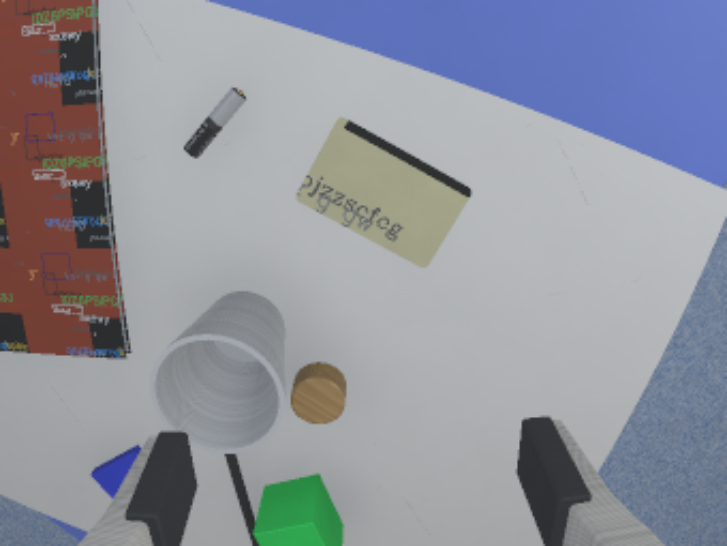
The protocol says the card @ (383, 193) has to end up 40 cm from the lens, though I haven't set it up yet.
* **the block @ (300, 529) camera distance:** 38.2 cm
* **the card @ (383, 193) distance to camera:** 36.2 cm
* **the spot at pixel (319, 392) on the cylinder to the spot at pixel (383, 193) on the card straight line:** 12.2 cm
